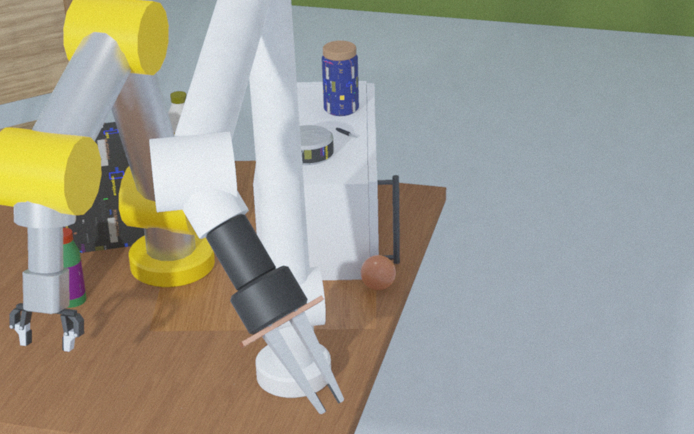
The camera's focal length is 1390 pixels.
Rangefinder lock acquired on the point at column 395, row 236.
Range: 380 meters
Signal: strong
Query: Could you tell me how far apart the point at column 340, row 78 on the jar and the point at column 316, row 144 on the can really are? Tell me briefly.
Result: Just about 0.18 meters.
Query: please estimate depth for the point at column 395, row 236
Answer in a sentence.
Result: 380 meters can't be right. It looks like about 2.29 meters.
